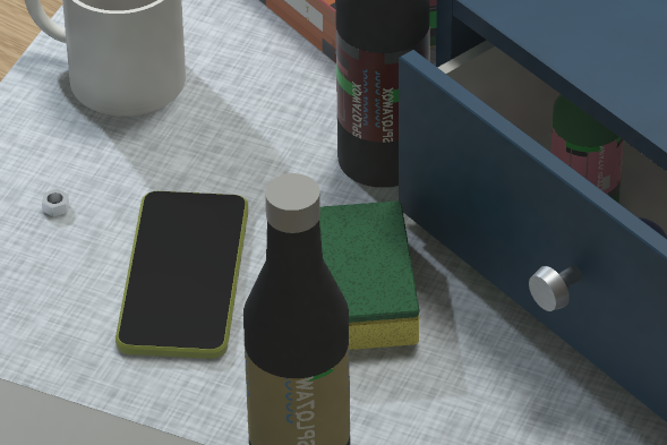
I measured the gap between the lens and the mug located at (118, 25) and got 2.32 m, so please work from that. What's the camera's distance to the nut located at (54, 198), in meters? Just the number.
2.31
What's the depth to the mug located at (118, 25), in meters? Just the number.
2.32
